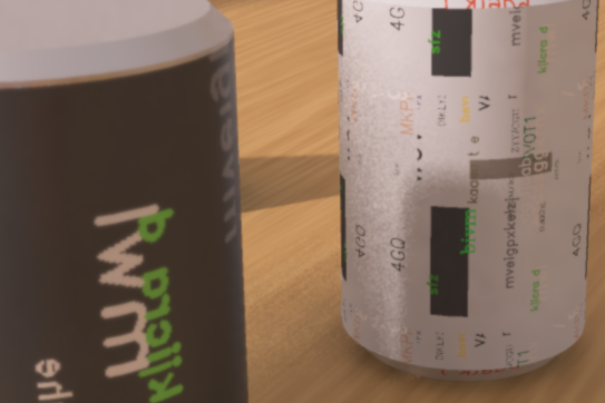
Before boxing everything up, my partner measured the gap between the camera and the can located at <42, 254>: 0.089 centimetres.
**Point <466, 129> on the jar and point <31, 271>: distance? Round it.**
about 13 centimetres

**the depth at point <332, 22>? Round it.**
about 79 centimetres

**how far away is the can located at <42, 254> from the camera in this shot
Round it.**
Roughly 22 centimetres. The 0.089 centimetres figure must have the wrong number or unit.

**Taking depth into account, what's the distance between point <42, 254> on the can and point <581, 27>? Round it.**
about 16 centimetres

